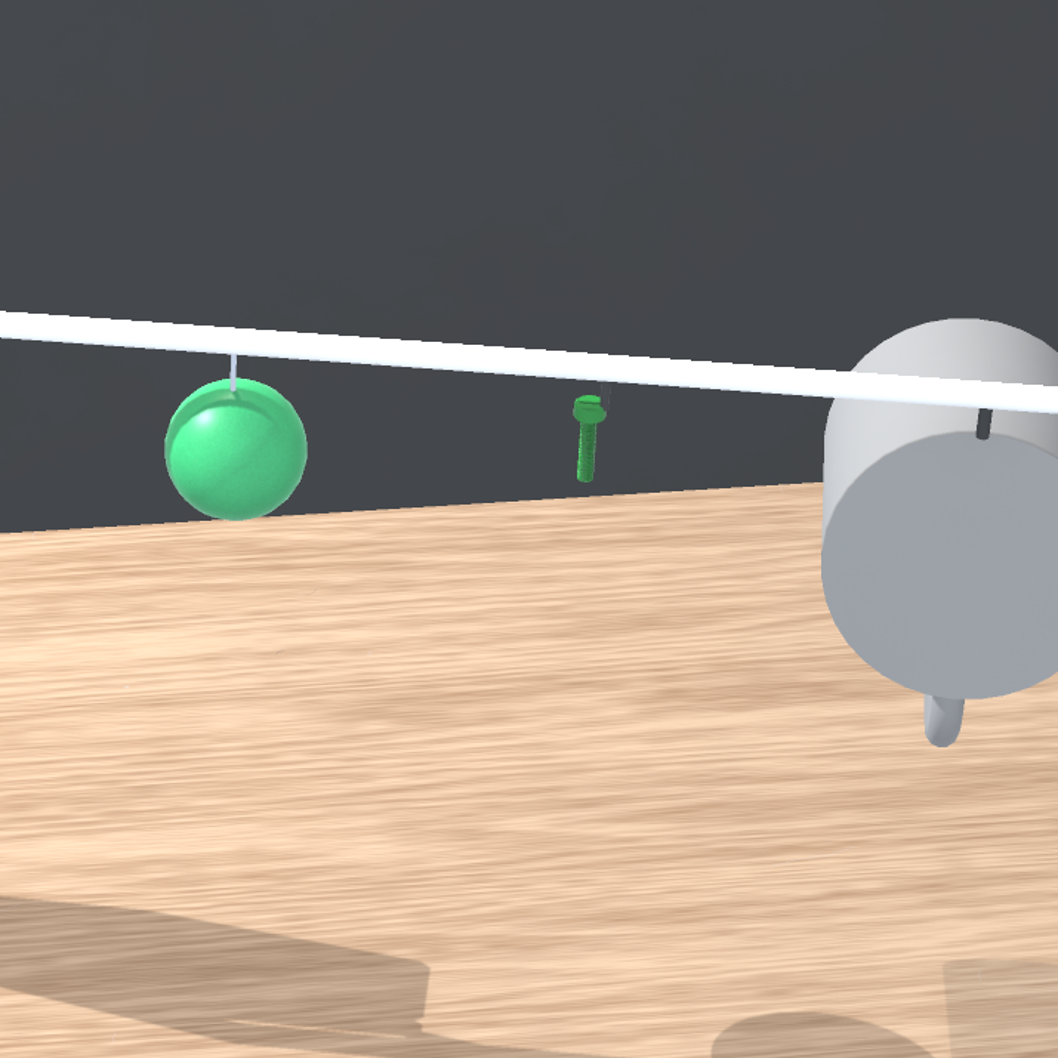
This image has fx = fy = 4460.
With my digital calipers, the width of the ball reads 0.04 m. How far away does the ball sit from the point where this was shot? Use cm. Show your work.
Actual size = 4.0 cm (from the question)
Edges: (186, 499), (285, 400)
Apparent size = sqrt((285 - 186)**2 + (499 - 400)**2) = 140 px
Distance from the camera = focal length * actual size / apparent size = 4460 * 4.0 / 140 = 127.4 cm
